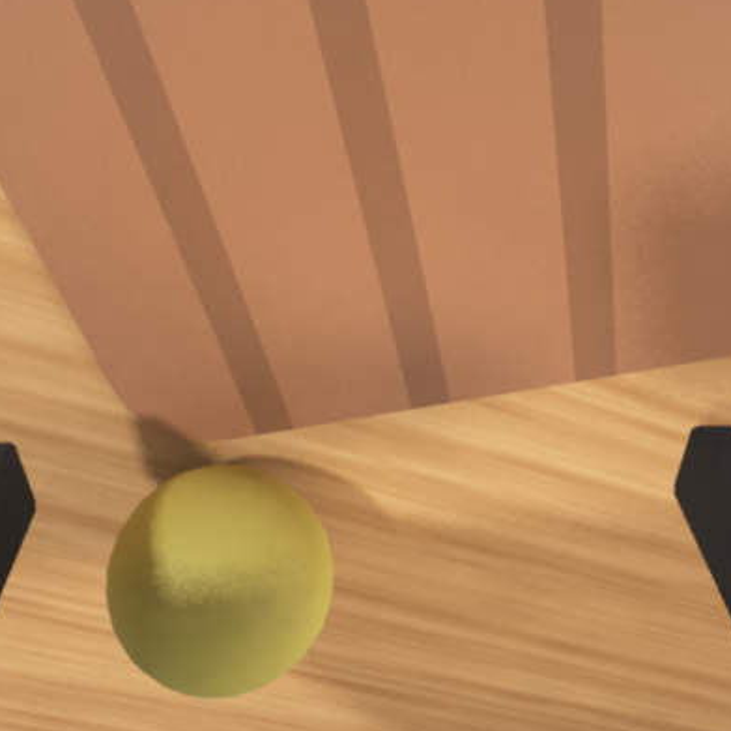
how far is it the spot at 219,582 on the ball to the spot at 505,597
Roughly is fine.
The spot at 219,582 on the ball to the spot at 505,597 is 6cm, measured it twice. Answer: 6cm
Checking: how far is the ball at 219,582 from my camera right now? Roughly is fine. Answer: 9cm
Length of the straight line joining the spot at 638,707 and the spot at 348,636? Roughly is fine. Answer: 6cm
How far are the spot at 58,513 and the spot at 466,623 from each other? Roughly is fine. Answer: 7cm
